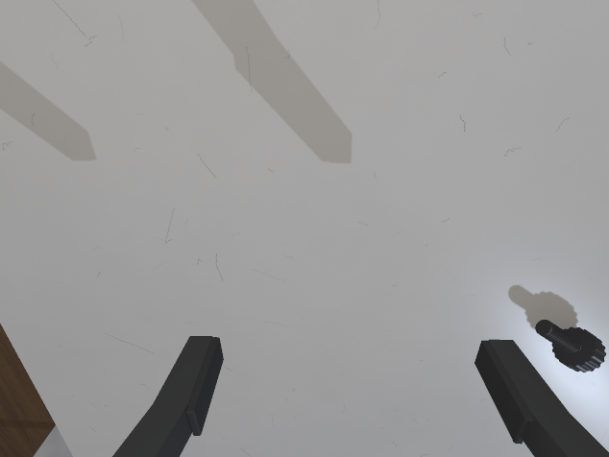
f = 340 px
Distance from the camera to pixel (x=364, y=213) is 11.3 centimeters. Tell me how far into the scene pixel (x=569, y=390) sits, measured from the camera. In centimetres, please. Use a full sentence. Seen from the camera, pixel (x=569, y=390) lies at a depth of 14.7 cm.
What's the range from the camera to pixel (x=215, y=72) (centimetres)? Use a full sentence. Pixel (x=215, y=72) is at a depth of 9.5 cm.
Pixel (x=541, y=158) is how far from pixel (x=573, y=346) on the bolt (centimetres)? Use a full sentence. The distance from pixel (x=573, y=346) on the bolt to pixel (x=541, y=158) is 7.1 cm.
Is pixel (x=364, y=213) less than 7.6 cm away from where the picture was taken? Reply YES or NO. NO
